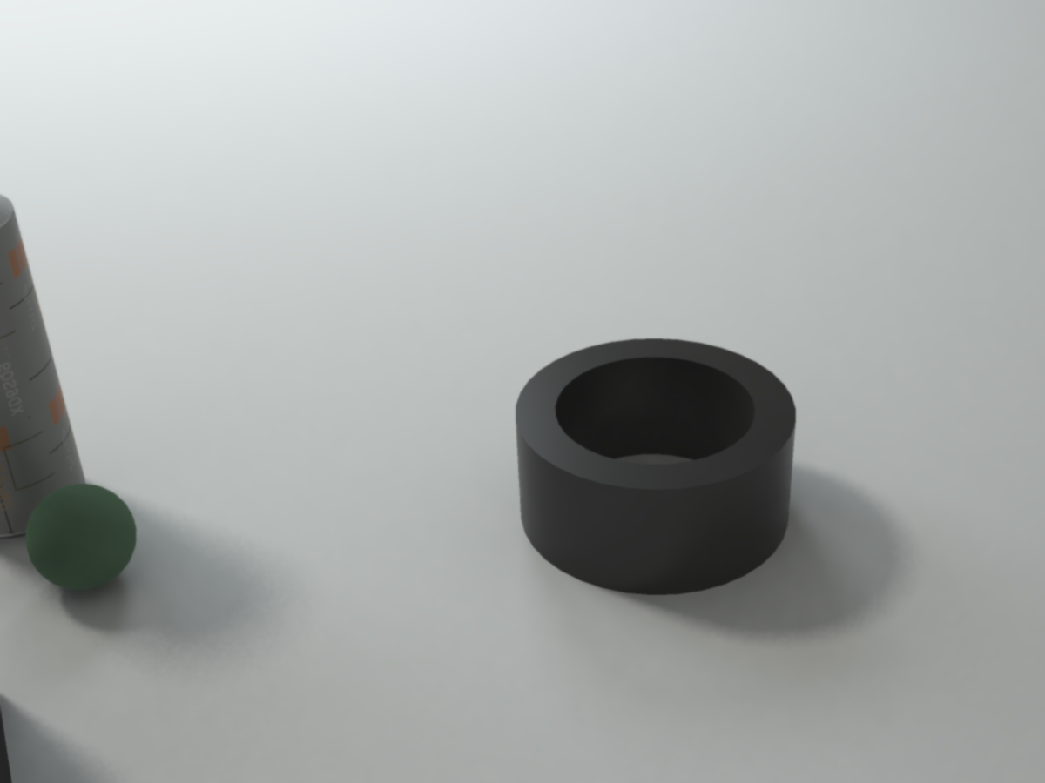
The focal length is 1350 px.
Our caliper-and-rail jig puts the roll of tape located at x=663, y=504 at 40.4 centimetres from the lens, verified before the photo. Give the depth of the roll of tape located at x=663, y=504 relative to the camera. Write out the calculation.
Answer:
Distance ≈ 40.4 cm (as stated)
Answer: 40.4 cm
